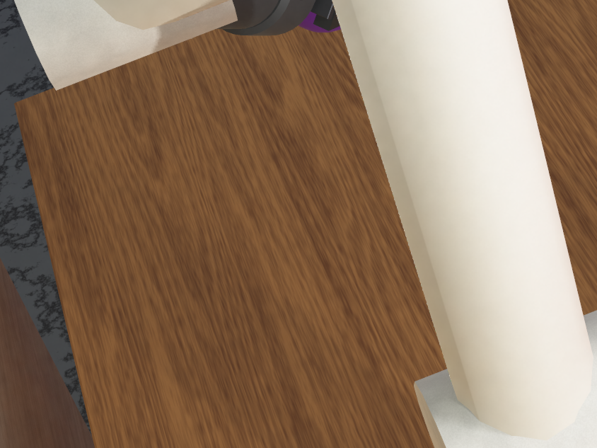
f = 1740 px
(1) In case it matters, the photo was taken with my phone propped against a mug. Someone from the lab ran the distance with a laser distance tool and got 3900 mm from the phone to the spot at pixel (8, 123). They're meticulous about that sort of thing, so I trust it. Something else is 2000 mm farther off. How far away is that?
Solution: That would be 5900 mm.
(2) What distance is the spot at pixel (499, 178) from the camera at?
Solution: The range from the camera to the spot at pixel (499, 178) is 1133 mm.
